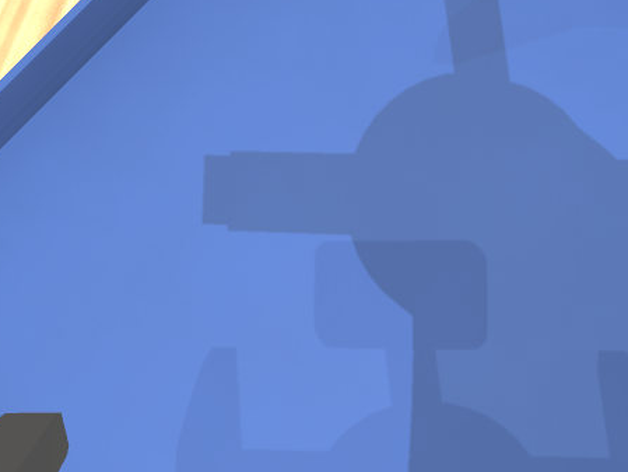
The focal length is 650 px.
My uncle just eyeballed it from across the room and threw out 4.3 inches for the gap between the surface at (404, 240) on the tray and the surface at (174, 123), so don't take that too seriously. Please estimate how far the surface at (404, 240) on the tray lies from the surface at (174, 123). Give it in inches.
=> 3.4 inches
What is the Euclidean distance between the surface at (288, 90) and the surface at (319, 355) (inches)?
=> 3.4 inches
